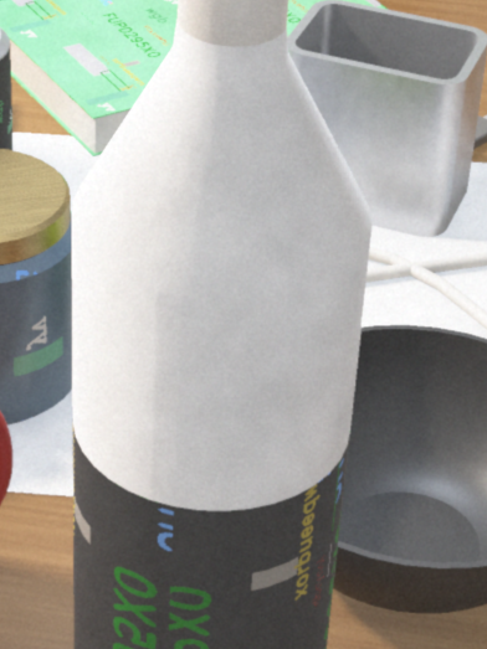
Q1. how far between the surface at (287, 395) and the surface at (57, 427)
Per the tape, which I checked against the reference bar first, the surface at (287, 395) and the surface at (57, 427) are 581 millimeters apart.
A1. Using the given value, 581 millimeters.

